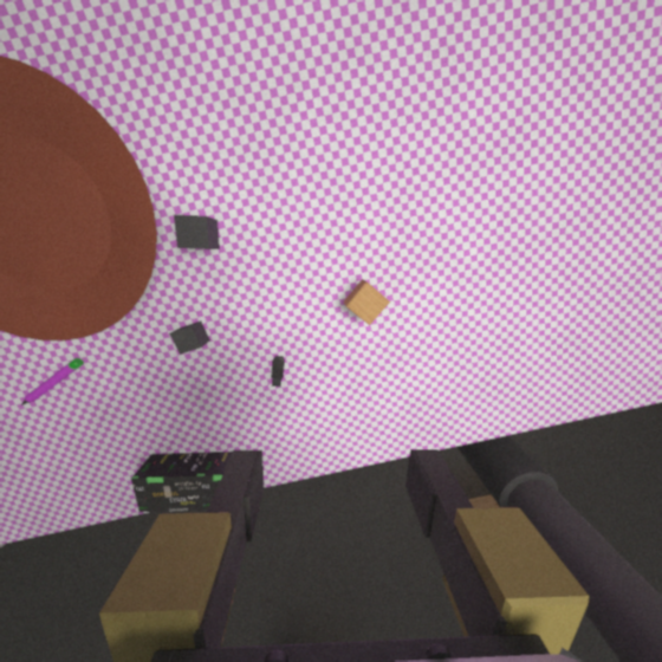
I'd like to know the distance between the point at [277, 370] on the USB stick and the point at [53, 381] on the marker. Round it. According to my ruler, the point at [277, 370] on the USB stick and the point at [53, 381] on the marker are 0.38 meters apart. 0.38 meters
